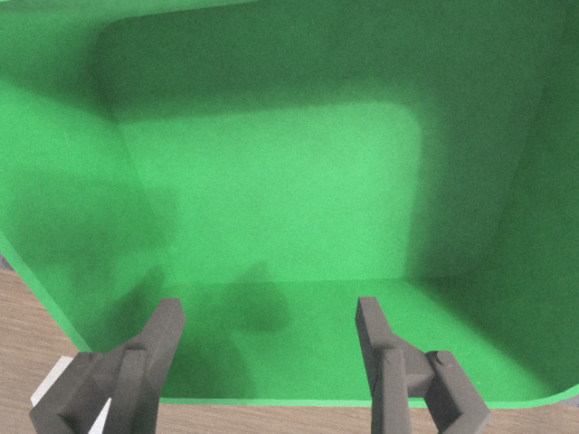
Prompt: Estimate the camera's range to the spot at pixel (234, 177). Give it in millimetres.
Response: around 180 millimeters

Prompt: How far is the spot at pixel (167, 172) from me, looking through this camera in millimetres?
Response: around 181 millimeters

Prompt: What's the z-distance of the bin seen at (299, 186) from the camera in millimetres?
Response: around 181 millimeters

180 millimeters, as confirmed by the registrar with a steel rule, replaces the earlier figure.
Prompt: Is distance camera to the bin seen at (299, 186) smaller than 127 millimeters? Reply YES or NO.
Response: NO

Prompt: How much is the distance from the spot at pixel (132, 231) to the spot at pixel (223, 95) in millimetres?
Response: around 94 millimeters

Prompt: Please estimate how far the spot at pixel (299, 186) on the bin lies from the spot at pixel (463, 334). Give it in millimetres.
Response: around 129 millimeters

